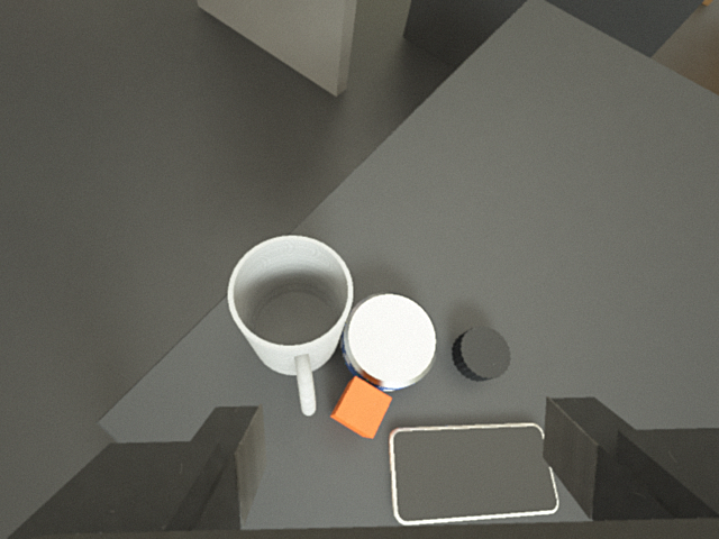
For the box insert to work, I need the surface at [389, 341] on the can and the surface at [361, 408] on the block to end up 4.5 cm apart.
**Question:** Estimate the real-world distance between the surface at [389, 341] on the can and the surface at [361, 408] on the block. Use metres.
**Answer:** 0.062 m

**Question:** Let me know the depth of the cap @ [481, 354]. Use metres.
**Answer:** 0.321 m

